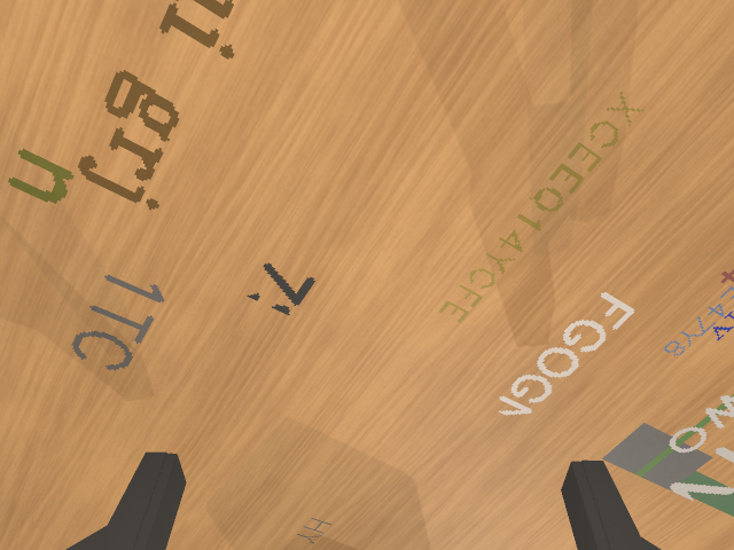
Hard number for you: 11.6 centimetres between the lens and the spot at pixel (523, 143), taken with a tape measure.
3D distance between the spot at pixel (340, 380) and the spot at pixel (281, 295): 3 centimetres
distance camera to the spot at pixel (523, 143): 11.6 centimetres
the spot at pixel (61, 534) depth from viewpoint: 17 centimetres
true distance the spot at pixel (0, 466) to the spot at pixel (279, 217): 10.7 centimetres
